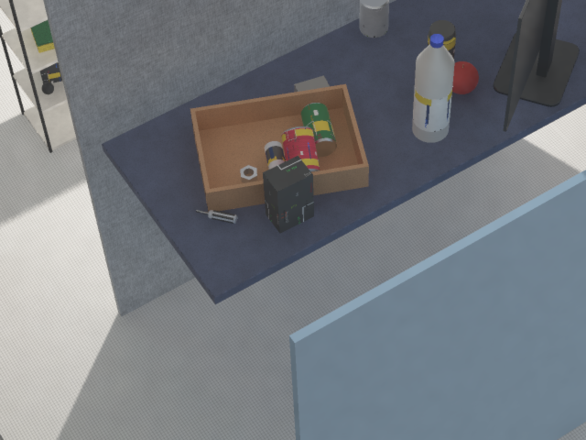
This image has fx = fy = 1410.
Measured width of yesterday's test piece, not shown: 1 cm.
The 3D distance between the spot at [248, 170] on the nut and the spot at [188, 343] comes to 99 cm.
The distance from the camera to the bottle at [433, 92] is 323 cm.
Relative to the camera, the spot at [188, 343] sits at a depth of 417 cm.
